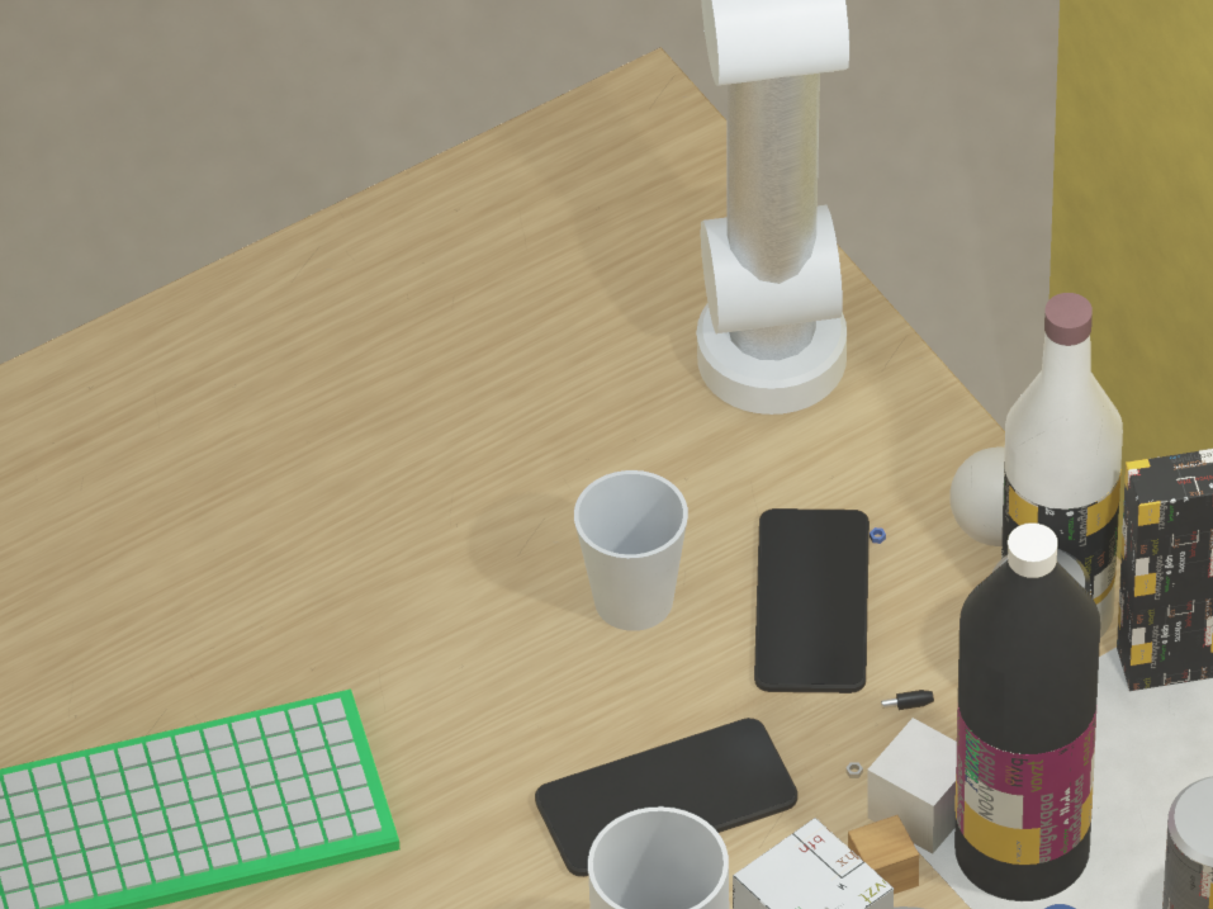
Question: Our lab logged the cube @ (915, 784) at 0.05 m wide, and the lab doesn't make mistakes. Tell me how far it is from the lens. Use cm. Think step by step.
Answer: Actual size = 5.0 cm (as stated)
Edge pixels: (876, 759), (954, 803)
Size in the image = √((954 − 876)² + (803 − 759)²) = 90 px
Focal length ≈ 7000 px
Depth = focal length × actual size ÷ size in the image = 7000 × 5.0 ÷ 90 = 388.9 cm
